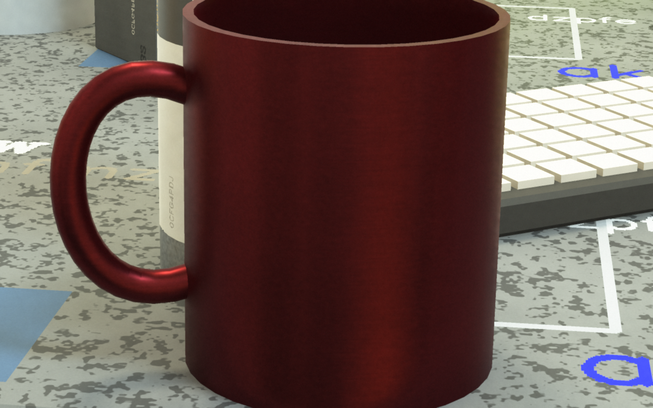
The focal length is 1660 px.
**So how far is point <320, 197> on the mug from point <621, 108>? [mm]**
303

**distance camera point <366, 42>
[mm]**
497

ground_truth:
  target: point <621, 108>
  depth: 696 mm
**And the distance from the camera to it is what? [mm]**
696

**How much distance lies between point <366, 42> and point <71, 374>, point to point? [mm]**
131

